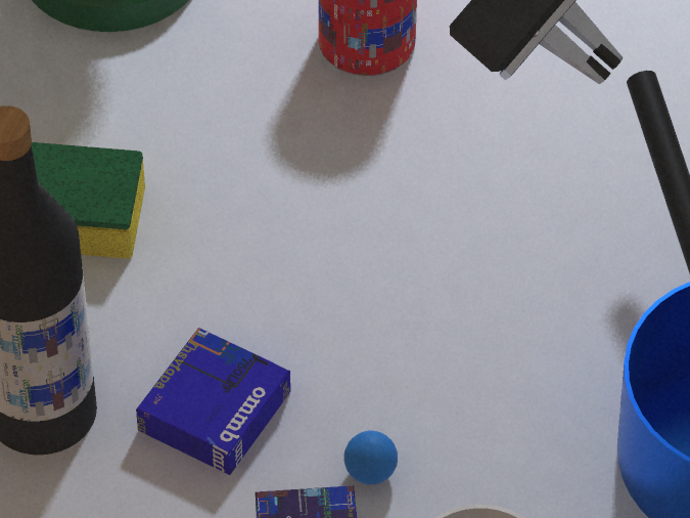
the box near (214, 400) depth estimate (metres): 2.1
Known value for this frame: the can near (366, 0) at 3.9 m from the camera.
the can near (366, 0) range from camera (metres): 3.9
